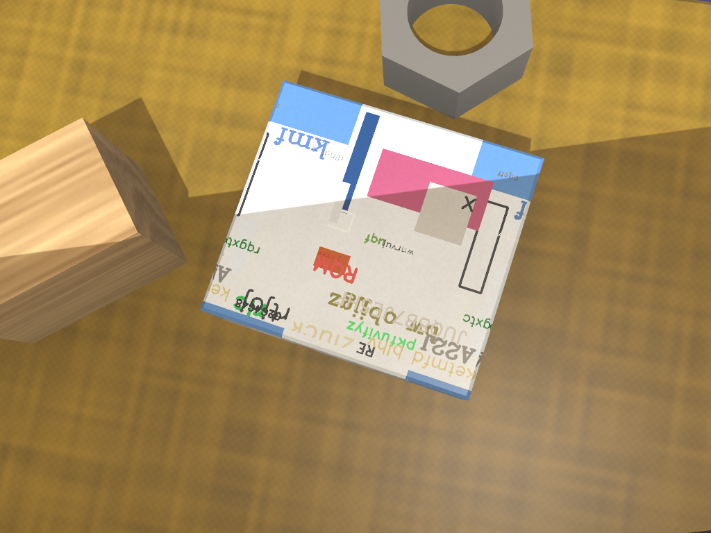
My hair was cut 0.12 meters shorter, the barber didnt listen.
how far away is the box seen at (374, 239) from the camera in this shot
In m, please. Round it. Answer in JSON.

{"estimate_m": 0.19}

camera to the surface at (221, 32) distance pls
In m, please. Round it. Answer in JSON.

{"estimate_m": 0.23}

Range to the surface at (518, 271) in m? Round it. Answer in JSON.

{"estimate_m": 0.22}

